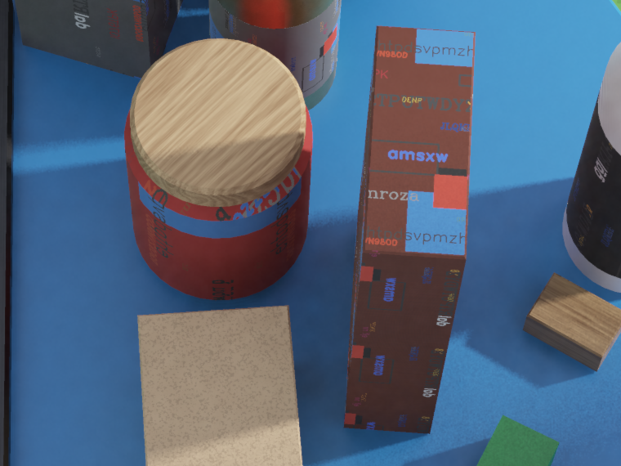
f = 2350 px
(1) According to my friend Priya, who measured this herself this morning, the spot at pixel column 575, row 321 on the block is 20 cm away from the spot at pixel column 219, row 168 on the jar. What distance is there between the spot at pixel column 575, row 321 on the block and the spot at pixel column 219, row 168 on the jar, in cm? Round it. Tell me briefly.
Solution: The stated value is 20 cm.
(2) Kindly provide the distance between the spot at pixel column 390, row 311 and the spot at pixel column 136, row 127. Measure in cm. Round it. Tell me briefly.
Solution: Straight line: 15 cm.
